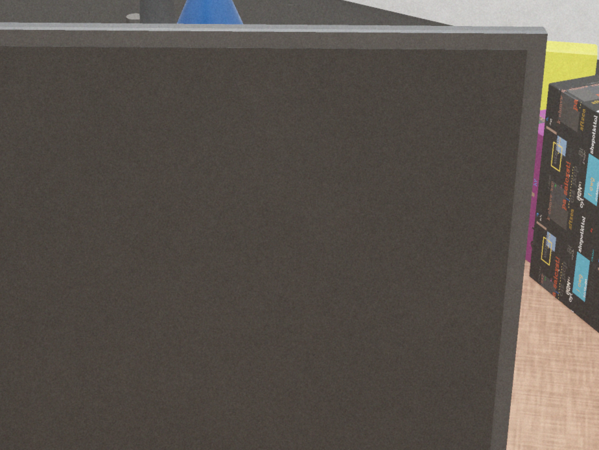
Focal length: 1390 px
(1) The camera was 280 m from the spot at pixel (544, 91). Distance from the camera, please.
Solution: Roughly 284 cm. The 280 m figure must have the wrong number or unit.
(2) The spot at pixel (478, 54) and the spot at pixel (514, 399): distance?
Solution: Just about 52.5 cm.
